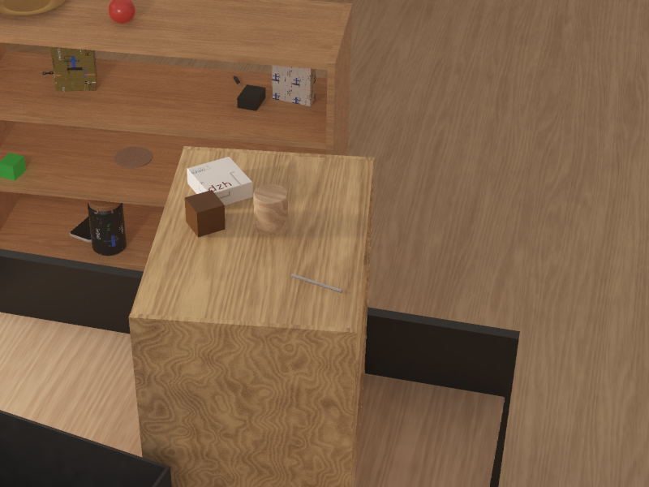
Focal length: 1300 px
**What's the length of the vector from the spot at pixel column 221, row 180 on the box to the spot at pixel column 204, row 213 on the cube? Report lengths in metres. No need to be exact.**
0.1

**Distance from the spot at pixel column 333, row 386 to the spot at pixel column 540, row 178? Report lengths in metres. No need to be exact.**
2.8

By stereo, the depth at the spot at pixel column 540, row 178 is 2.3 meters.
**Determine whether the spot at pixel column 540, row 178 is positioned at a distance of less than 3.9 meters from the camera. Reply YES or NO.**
YES

